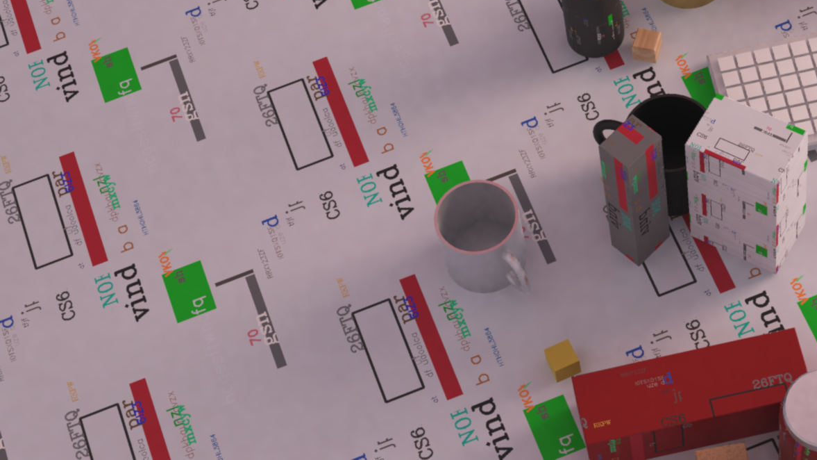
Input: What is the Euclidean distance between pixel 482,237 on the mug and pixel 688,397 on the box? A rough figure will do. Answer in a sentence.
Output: I'd say 1 ft.
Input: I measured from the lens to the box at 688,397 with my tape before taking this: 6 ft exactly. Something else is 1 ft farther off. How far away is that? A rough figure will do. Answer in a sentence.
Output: That would be 7 ft.
